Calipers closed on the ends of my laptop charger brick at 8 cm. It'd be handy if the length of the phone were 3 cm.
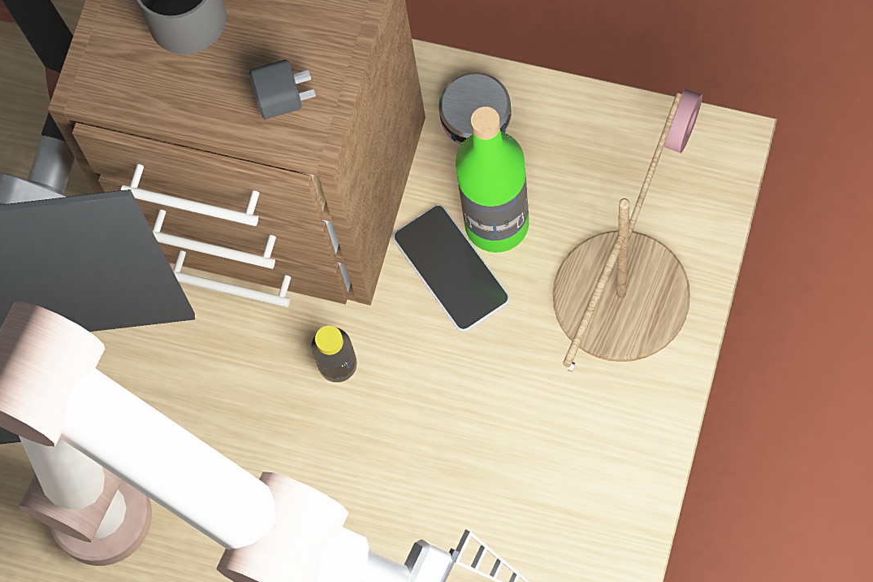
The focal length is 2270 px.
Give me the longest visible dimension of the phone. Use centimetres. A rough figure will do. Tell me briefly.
Around 15 cm, longest side.

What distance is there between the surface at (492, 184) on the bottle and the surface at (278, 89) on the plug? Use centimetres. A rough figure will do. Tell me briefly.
32 cm

